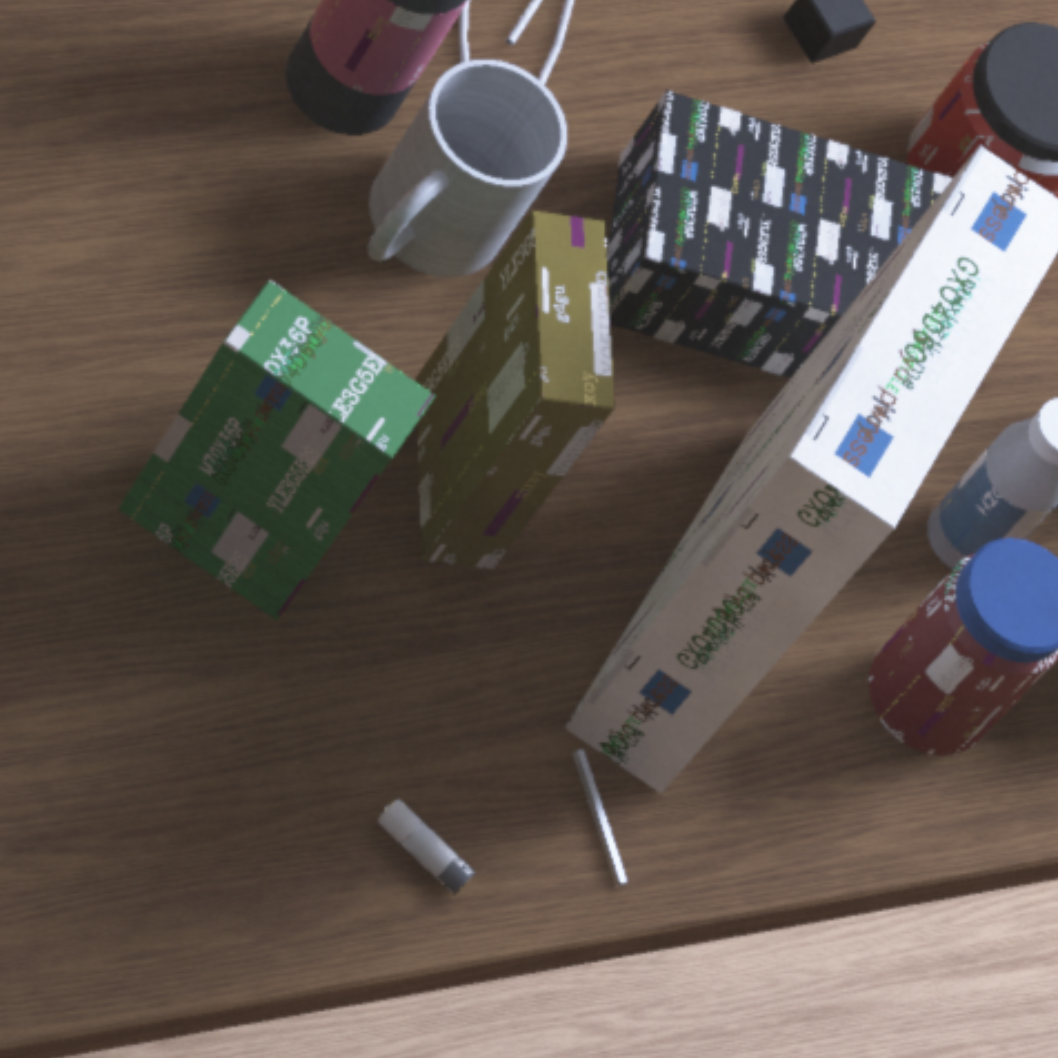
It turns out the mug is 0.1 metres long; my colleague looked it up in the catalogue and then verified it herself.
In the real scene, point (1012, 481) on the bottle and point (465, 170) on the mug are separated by 0.27 metres, point to point.
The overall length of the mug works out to 0.1 metres.
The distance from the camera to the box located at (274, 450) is 2.29 metres.
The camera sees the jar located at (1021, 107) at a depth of 2.54 metres.
